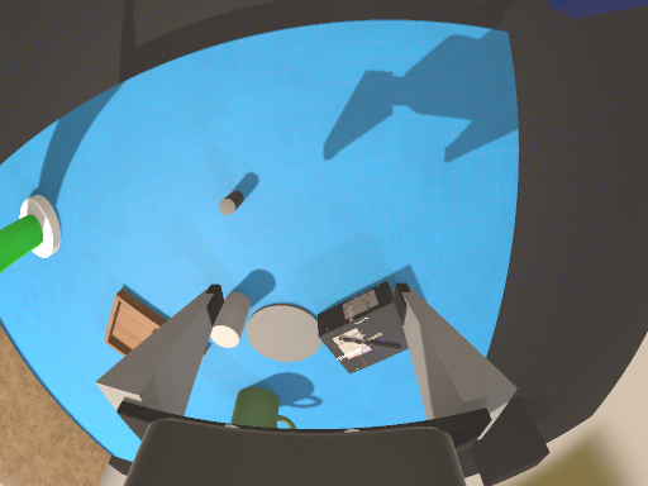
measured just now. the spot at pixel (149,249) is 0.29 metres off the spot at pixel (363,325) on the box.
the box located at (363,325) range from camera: 0.32 metres
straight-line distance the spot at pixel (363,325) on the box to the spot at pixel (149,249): 0.29 metres
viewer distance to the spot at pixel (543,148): 1.21 metres
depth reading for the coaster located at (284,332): 0.37 metres
